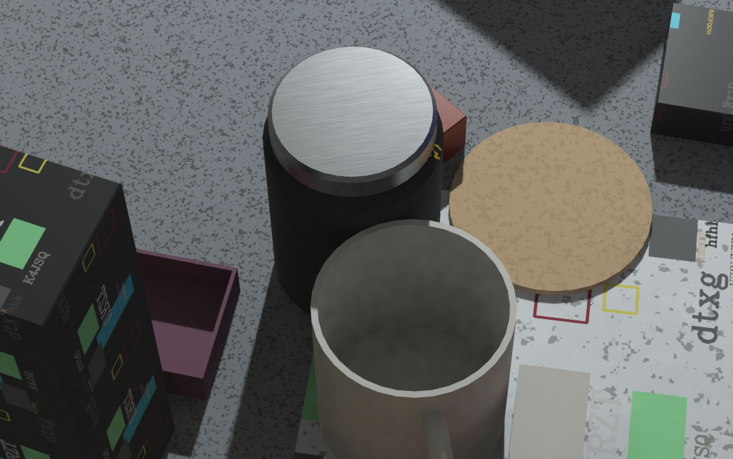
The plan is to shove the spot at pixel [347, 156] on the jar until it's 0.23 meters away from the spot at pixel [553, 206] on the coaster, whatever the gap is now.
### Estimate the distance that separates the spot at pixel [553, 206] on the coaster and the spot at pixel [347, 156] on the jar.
0.17 meters

